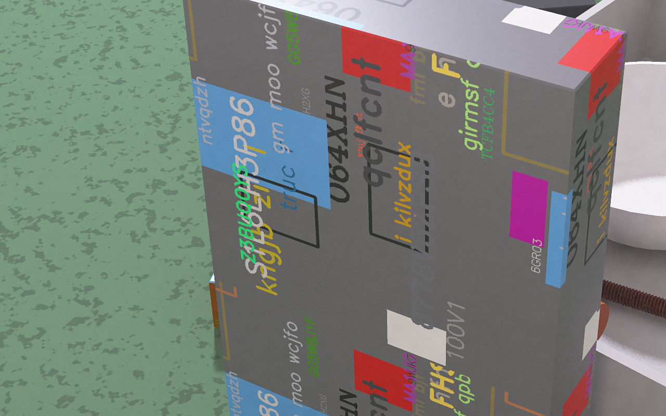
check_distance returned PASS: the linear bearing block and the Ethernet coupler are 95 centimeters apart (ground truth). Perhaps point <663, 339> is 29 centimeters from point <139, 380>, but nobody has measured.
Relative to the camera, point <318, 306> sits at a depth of 68.8 centimeters.
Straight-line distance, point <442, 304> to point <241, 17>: 15.7 centimeters.
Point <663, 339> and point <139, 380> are 31.1 centimeters apart.
